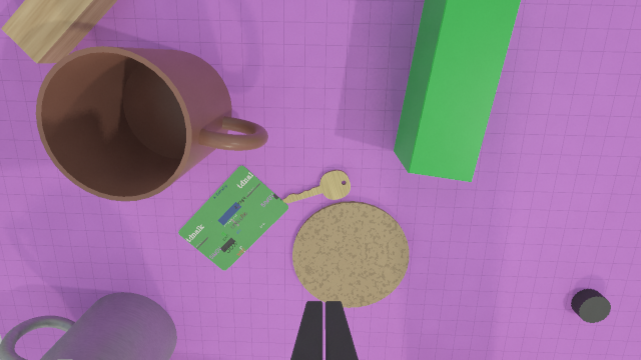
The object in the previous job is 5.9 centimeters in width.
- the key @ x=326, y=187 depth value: 32.8 centimeters.
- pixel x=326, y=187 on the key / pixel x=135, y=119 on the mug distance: 16 centimeters.
